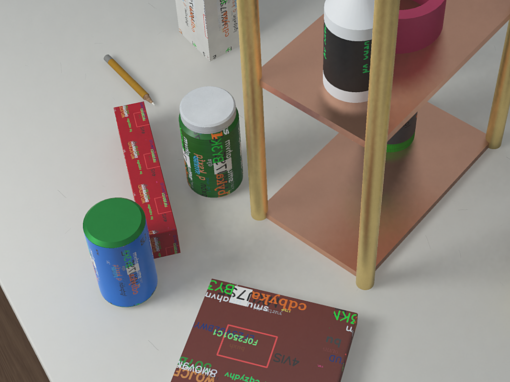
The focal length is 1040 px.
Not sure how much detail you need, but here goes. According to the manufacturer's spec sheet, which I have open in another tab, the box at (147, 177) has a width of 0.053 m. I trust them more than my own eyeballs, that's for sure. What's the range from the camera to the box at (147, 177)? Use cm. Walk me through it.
True size = 5.3 cm, as given
Edges: (130, 184), (162, 176)
Apparent size = √((162 − 130)² + (184 − 176)²) = 33 px
Distance from the camera = focal length × true size / apparent size = 1040 × 5.3 / 33 = 167.0 cm
